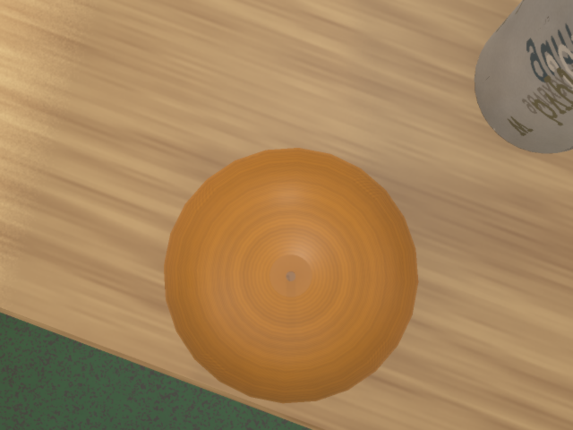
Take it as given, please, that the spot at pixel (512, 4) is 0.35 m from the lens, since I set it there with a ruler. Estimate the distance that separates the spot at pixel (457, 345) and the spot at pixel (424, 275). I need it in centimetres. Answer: 3.4
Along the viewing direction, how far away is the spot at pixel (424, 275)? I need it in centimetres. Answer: 34.2
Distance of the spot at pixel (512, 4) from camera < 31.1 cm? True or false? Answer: false
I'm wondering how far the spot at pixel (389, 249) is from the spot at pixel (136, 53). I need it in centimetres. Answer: 16
